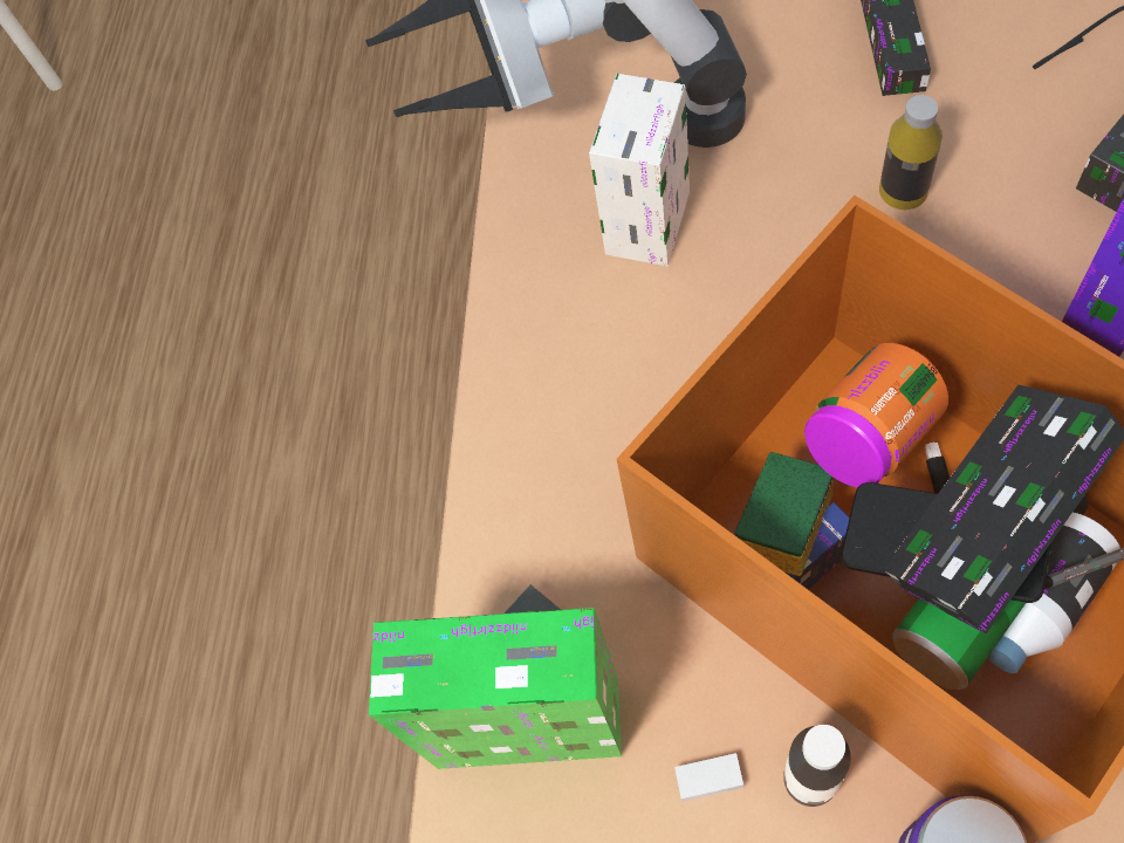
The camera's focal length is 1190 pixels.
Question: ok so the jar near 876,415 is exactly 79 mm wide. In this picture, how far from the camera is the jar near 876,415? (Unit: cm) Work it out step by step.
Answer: Real size ≈ 7.9 cm (from the question)
Edges: (840, 380), (912, 449)
Size in the image = √((912 − 840)² + (449 − 380)²) = 100 px
Depth = focal length × real size ÷ size in the image = 1190 × 7.9 ÷ 100 = 94.0 cm
